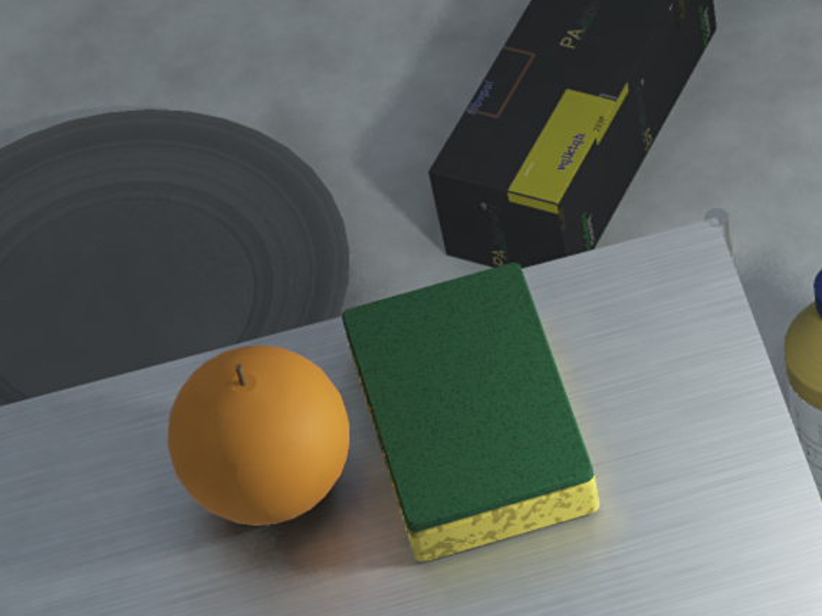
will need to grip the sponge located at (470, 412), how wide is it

0.07 meters.

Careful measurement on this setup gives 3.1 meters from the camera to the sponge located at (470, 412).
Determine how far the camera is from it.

3.1 meters.

